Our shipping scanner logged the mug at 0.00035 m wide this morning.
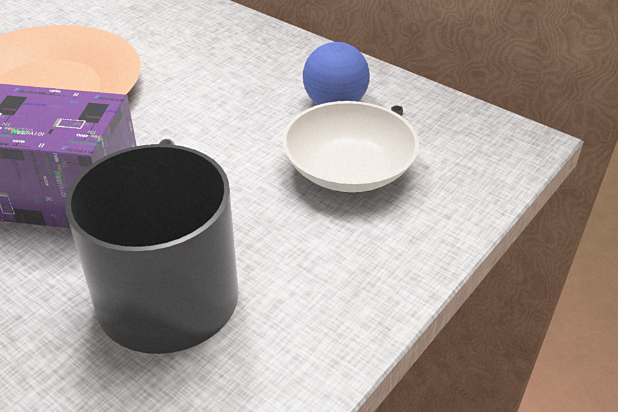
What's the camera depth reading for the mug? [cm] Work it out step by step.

0.00035 m can't be right, so I'll go by the picture.
Physical span ~ 8.7 cm
Opposite edges: (83, 270), (233, 226)
Span in pixels = sqrt((233 - 83)**2 + (270 - 226)**2) = 156 px
Focal length ~ 720 px
Depth = focal length * physical span / span in pixels = 720 * 8.7 / 156 = 40.2 cm
